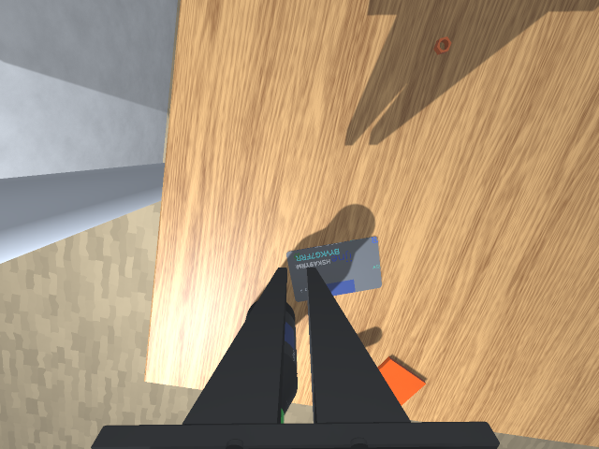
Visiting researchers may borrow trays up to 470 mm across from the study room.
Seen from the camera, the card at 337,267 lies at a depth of 245 mm.
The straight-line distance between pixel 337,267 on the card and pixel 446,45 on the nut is 198 mm.
